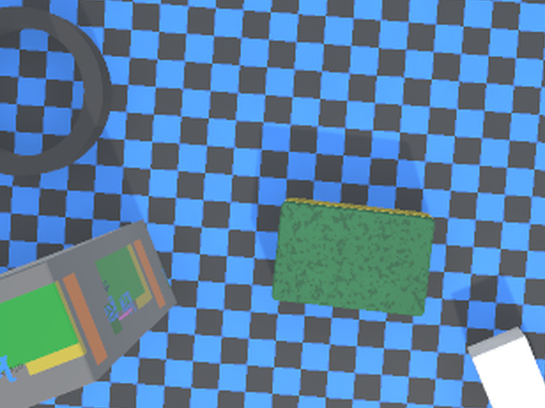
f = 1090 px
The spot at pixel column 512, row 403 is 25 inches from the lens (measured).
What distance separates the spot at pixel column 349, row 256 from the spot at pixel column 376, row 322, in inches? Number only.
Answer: 2.4
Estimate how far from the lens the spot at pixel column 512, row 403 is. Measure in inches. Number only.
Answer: 25
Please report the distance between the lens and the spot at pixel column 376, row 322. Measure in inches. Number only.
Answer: 26.3
